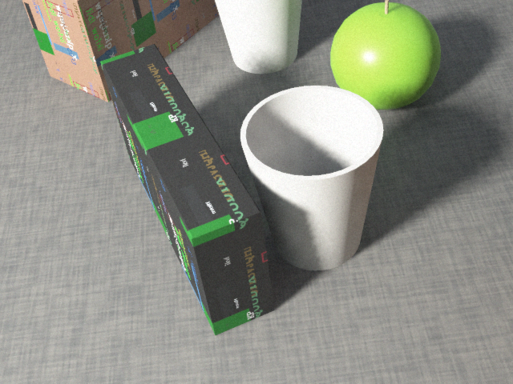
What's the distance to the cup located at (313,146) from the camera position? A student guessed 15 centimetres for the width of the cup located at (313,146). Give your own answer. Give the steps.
Actual span: about 7.0 cm
Edges: (259, 195), (378, 156)
Apparent span = sqrt((378 - 259)^2 + (195 - 156)^2) = 125 px
Focal length: about 730 px
Distance from the camera = focal length * actual span / apparent span = 730 * 7.0 / 125 = 40.9 cm
